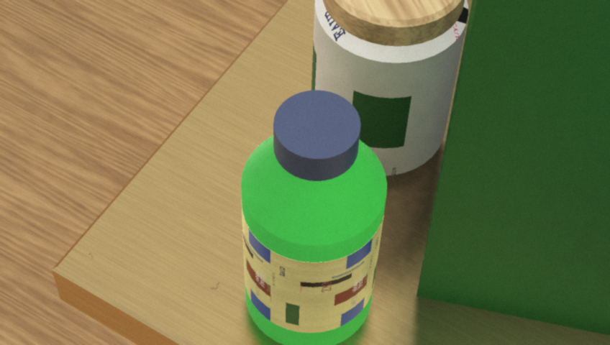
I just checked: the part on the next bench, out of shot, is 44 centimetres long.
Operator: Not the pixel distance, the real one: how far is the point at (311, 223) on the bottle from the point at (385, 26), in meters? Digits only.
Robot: 0.088
